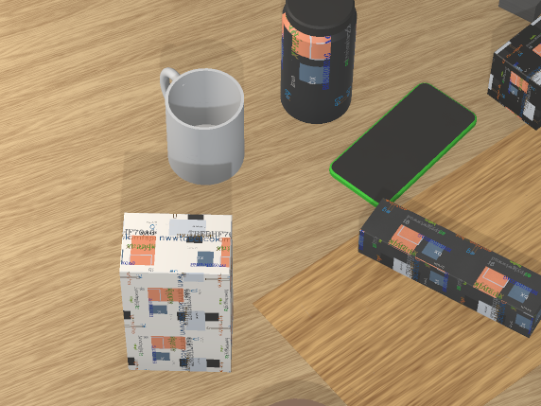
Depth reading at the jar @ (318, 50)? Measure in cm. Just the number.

188

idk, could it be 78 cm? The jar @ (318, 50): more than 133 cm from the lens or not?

Yes.

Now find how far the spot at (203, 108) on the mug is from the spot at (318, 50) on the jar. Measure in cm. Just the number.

14

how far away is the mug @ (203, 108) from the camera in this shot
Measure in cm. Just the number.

195

